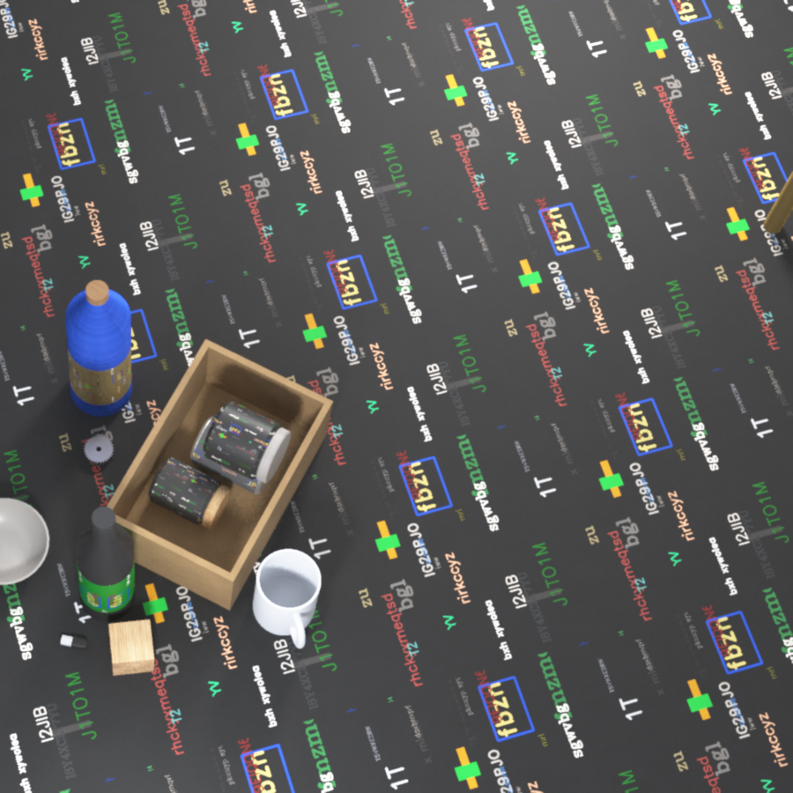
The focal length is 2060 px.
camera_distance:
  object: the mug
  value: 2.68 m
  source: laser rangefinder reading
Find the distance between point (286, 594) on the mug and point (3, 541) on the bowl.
Roughly 0.38 m.
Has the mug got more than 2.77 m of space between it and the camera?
No.
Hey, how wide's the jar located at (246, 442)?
Roughly 0.1 m.
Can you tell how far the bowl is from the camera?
Roughly 2.69 m.
